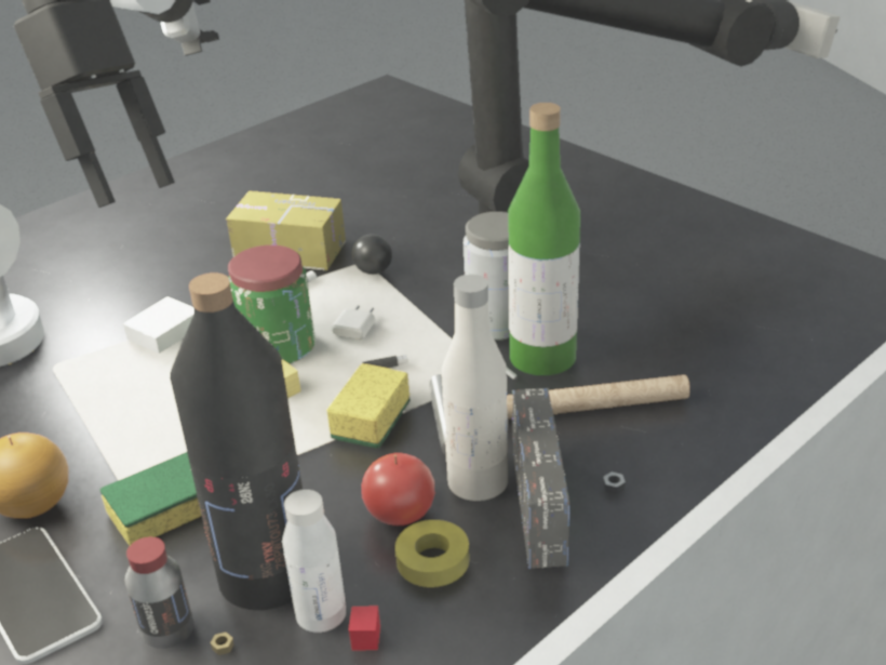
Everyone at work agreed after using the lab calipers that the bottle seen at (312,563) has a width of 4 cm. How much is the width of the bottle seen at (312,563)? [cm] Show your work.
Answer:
True size: about 4.0 cm, as given
There's nothing to calculate: the width is 4.0 cm.
